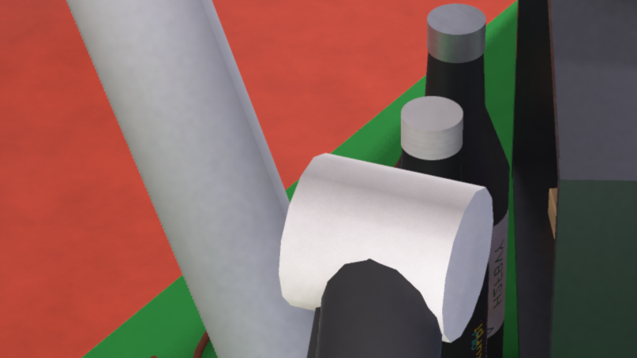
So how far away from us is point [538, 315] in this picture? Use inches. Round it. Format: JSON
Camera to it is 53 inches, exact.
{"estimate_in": 53}
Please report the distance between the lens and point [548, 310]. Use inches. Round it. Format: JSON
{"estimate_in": 53}
